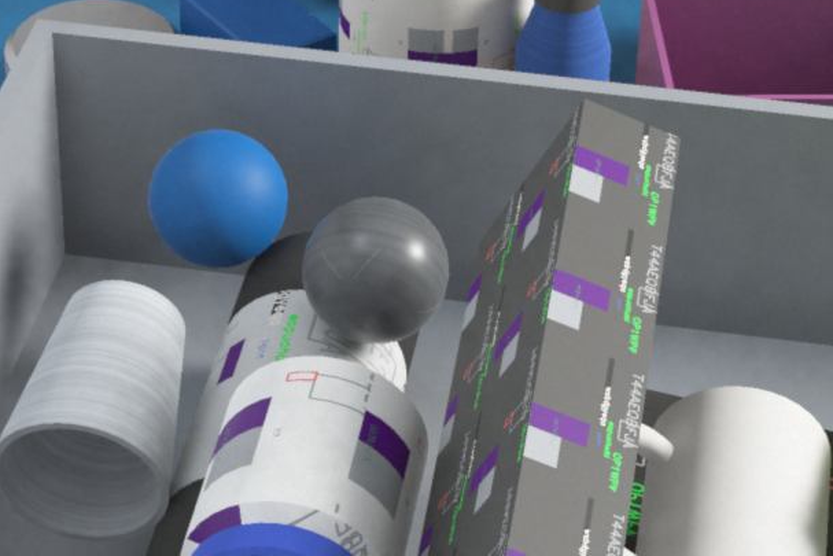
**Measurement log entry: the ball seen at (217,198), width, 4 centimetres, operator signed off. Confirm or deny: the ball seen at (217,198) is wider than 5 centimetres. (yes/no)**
No.

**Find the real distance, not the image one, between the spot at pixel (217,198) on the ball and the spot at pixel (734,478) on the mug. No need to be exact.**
Approx. 19 centimetres.

